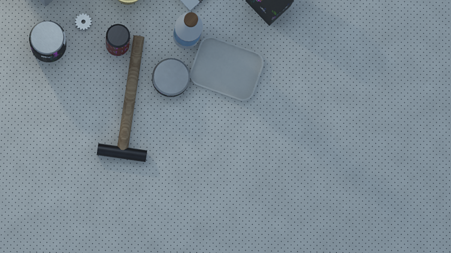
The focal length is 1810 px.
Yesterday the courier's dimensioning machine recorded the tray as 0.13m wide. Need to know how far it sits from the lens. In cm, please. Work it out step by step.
Real span = 13.0 cm (from the question)
Edges: (195, 57), (258, 80)
Span in pixels = √((258 - 195)² + (80 - 57)²) = 67 px
Depth = focal length × real span / span in pixels = 1810 × 13.0 / 67 = 351.2 cm
